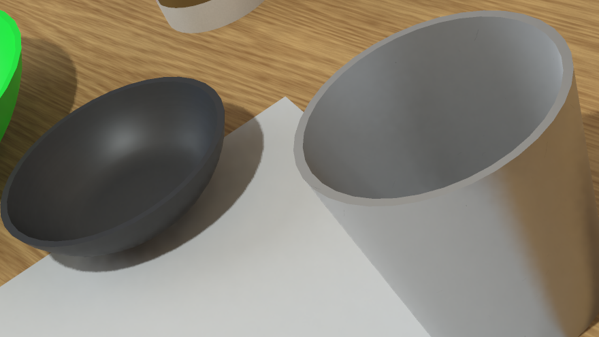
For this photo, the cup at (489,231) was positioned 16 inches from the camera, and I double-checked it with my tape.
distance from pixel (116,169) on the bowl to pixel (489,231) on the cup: 9.7 inches
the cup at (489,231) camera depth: 16 inches
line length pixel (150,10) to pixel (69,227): 6.4 inches
